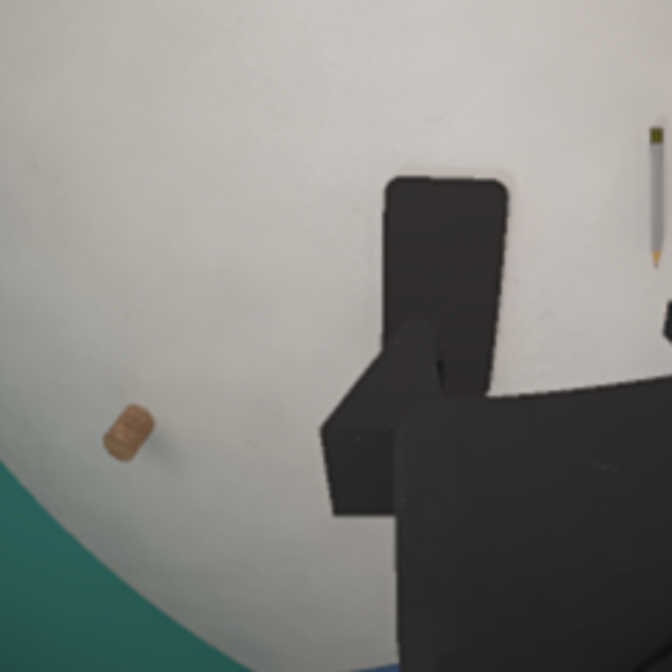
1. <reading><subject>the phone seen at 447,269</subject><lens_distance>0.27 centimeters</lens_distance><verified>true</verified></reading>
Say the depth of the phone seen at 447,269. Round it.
0.27 centimeters can't be right. It looks like about 32 centimeters.
